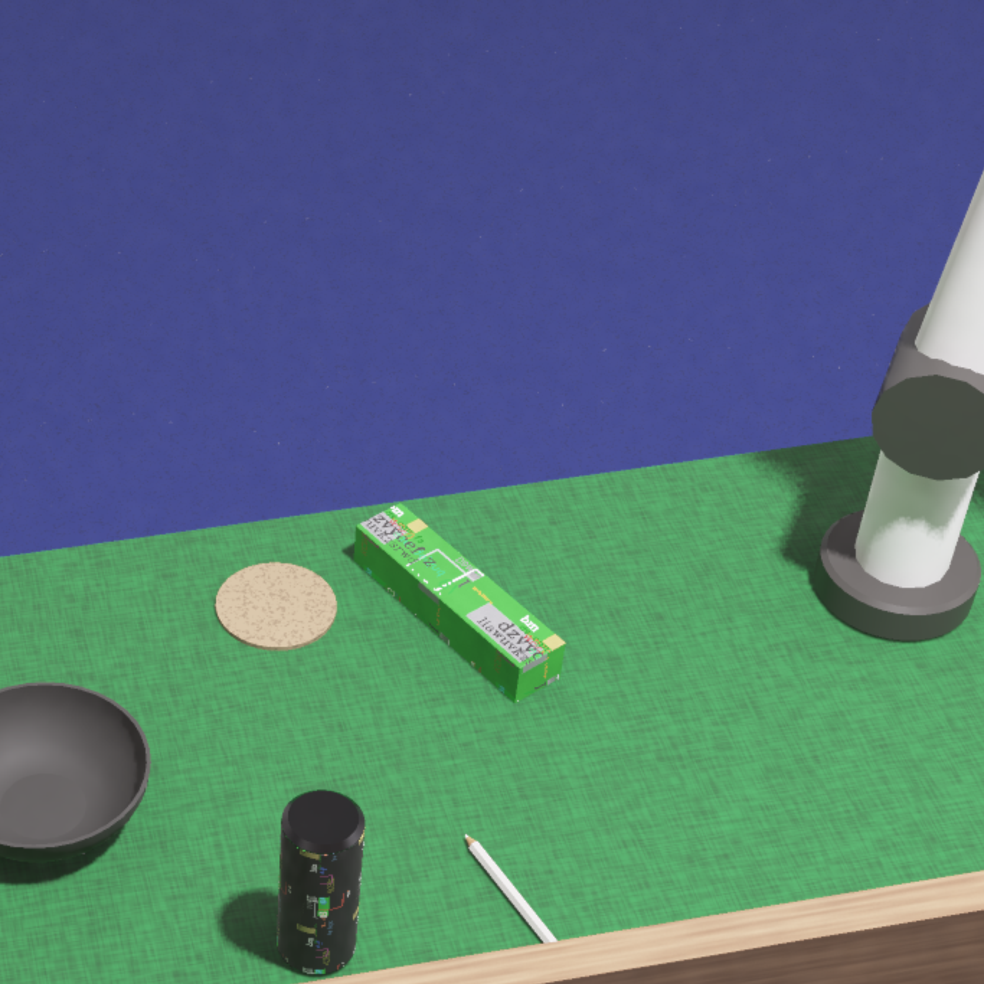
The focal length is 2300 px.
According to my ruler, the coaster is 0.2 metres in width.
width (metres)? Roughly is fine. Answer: 0.2
